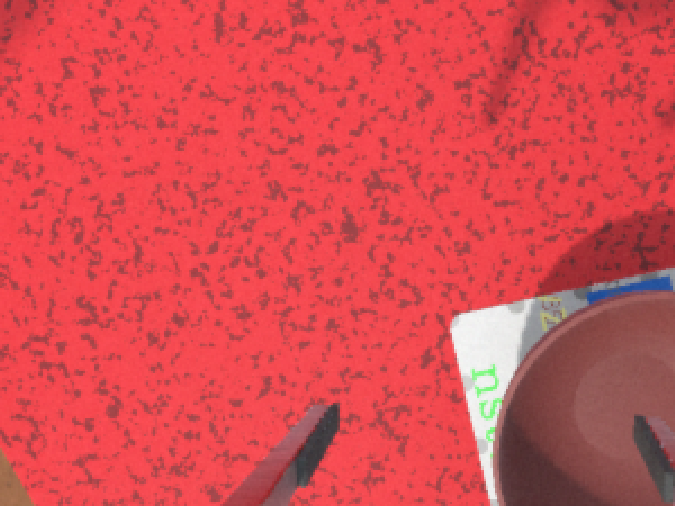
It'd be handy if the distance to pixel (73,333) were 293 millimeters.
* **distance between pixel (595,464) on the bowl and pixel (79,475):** 308 millimeters
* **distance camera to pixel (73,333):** 373 millimeters
